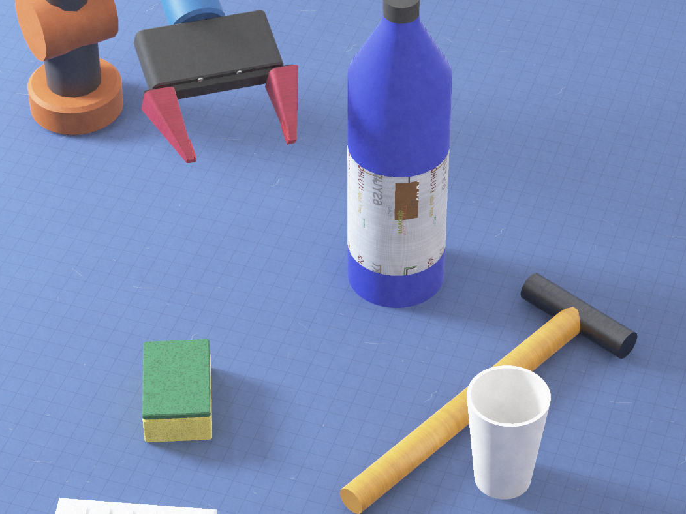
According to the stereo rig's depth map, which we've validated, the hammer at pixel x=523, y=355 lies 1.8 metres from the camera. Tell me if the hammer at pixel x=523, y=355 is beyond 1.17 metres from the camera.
Yes
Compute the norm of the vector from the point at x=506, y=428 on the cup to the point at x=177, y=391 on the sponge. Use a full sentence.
The segment joining the point at x=506, y=428 on the cup and the point at x=177, y=391 on the sponge has a length of 0.29 metres.
